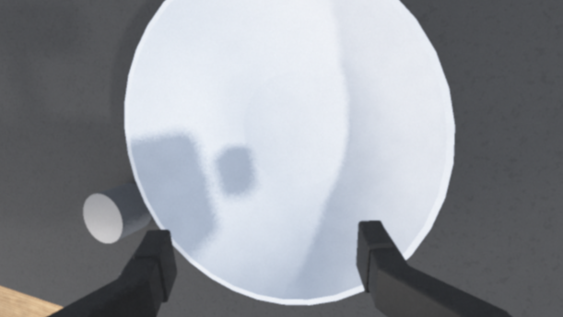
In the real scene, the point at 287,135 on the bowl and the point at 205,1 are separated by 9.4 cm, point to point.
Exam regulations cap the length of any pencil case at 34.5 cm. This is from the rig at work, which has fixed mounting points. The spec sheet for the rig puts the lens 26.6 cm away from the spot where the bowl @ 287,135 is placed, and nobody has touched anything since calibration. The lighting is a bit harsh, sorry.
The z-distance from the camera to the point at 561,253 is 21.8 cm.
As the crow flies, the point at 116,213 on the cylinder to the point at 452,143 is 25.9 cm.
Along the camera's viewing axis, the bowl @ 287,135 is 26.6 cm out.
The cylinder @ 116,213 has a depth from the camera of 30.5 cm.
